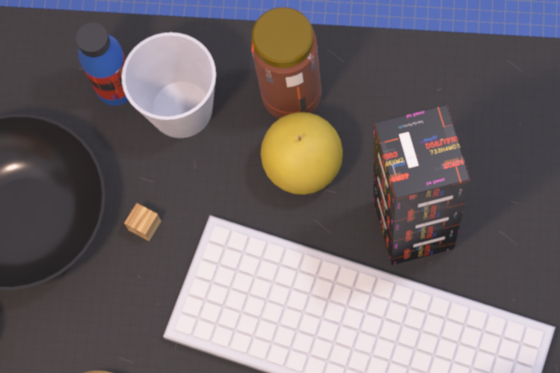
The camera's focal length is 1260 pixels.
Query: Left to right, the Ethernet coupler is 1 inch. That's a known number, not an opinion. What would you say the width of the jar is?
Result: roughly 2.3 inches
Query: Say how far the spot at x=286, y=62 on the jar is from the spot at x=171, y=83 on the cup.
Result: Around 7.6 inches.
